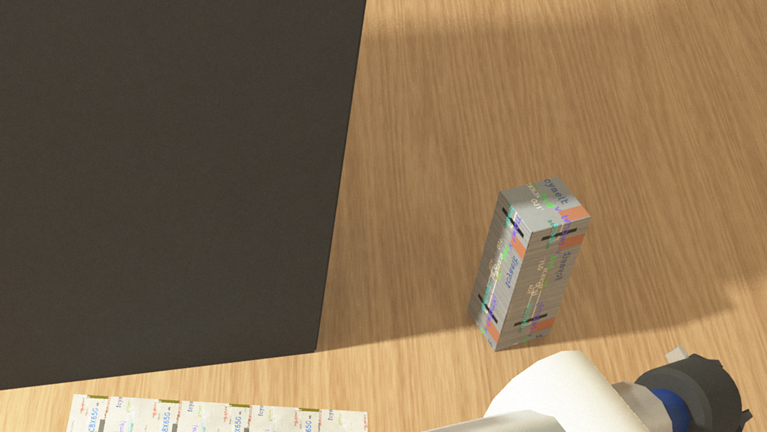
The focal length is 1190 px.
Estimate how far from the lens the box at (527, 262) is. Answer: about 121 cm
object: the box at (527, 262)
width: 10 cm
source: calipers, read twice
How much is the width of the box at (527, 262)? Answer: 10 cm
